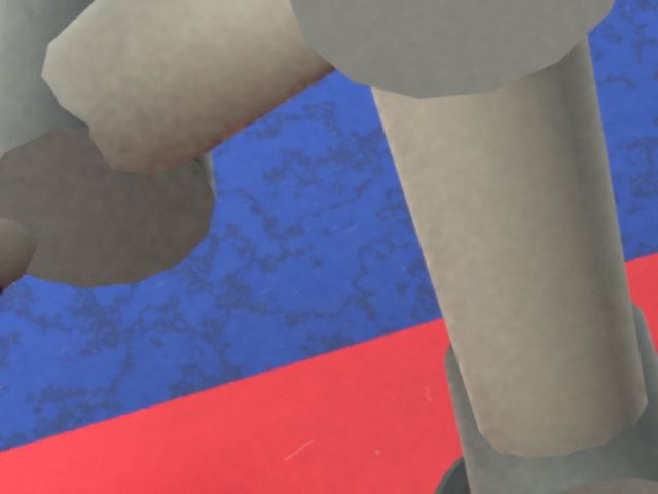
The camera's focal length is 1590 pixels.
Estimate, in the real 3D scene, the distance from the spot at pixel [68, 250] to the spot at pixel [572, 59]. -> 9.7 in
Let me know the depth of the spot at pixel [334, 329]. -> 77.8 in
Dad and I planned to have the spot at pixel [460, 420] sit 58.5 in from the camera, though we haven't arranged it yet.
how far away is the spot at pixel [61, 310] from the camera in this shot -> 79.3 in
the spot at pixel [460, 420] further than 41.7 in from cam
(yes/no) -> no
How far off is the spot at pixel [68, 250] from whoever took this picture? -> 25.4 in
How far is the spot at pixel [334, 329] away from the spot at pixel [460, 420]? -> 50.4 in
